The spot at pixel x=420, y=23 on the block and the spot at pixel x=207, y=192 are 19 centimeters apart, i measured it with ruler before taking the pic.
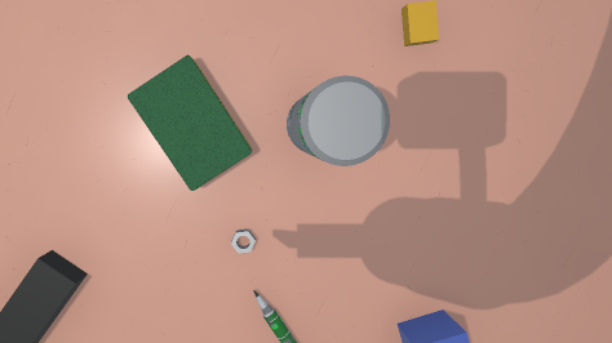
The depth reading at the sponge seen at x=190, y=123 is 28 centimeters.
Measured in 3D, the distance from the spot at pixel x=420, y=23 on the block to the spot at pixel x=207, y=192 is 19 centimeters.
